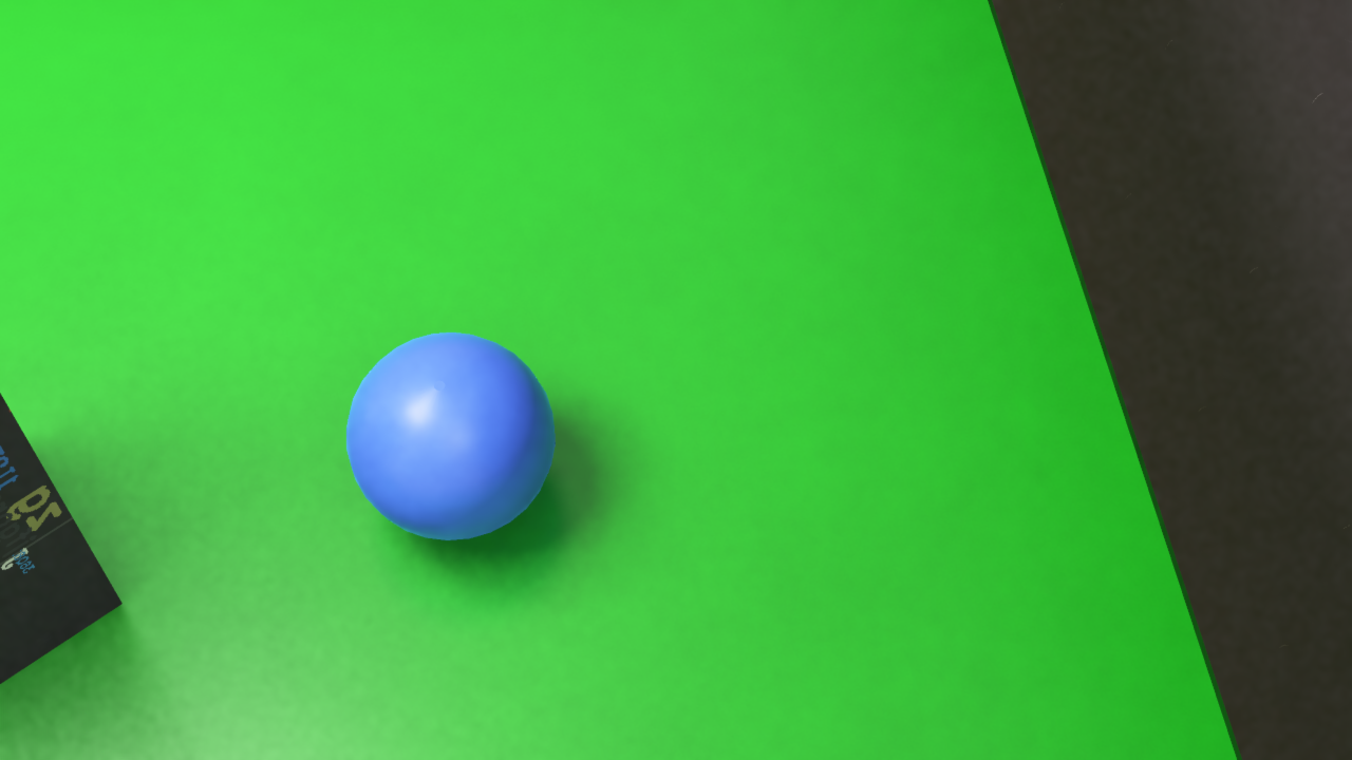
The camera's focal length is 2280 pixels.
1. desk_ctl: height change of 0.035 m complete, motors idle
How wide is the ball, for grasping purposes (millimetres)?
55
